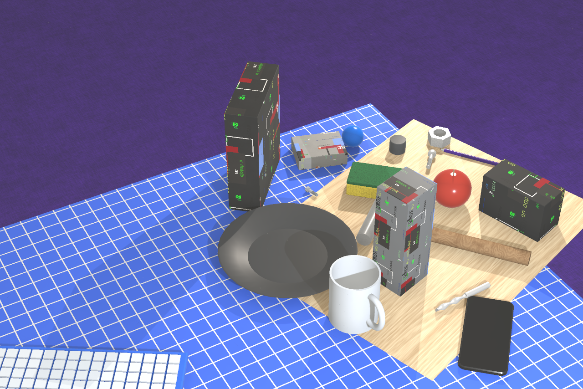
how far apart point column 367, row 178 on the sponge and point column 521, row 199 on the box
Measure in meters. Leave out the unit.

0.27

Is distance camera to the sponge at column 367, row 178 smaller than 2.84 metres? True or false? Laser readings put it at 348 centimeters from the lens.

False.

